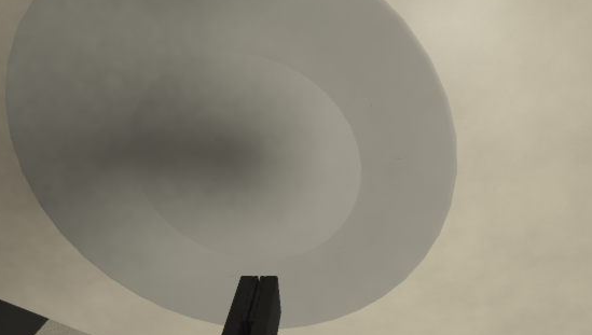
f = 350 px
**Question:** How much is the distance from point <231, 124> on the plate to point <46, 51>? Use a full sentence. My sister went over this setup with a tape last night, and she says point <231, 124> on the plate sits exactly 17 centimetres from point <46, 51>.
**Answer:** Measured in 3D, the distance from point <231, 124> on the plate to point <46, 51> is 17 centimetres.

